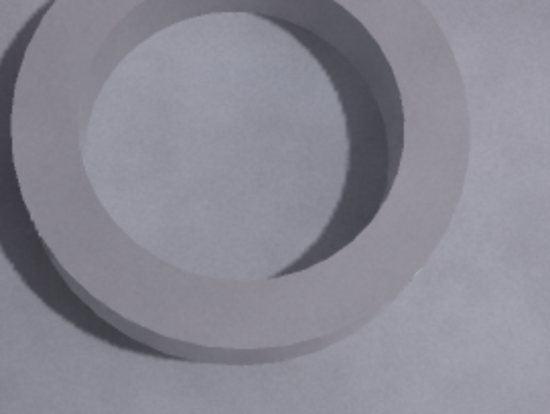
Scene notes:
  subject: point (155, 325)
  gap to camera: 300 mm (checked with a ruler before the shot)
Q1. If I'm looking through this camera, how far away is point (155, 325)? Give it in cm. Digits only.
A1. 30

